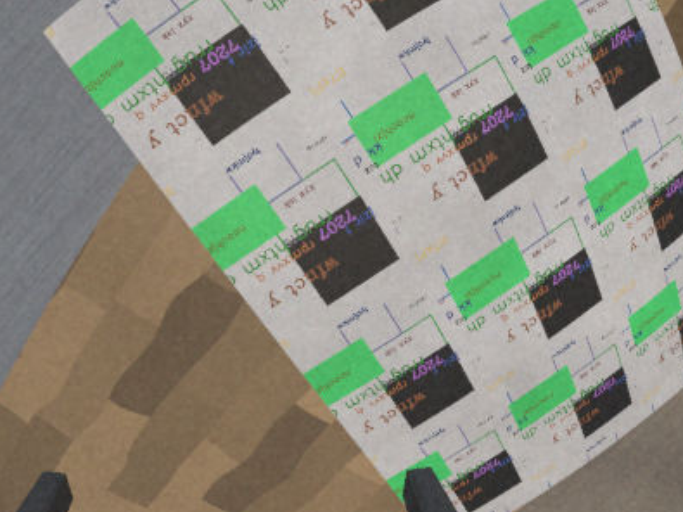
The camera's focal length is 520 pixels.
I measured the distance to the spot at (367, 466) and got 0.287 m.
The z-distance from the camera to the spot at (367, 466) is 0.287 m.
